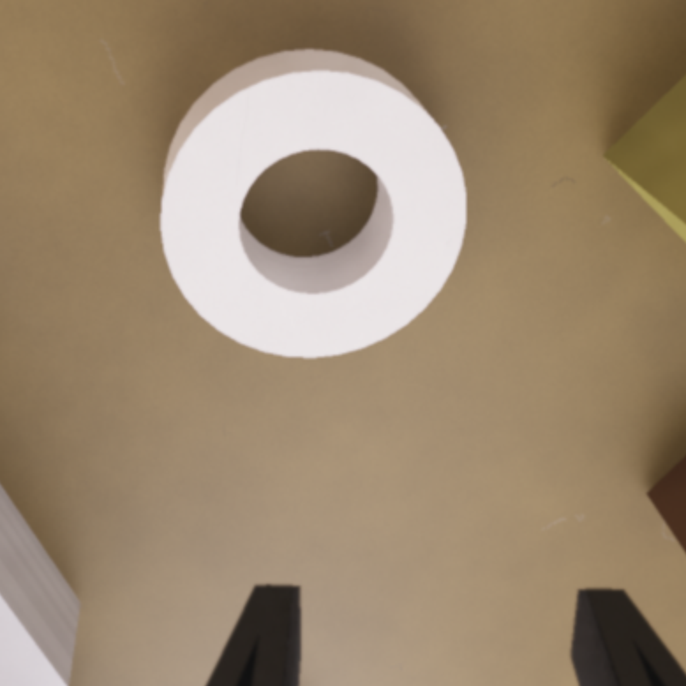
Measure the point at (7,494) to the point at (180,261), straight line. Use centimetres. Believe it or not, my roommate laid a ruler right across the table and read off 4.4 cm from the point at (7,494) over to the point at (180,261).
Taking depth into account, the point at (7,494) and the point at (180,261) are 4.4 cm apart.
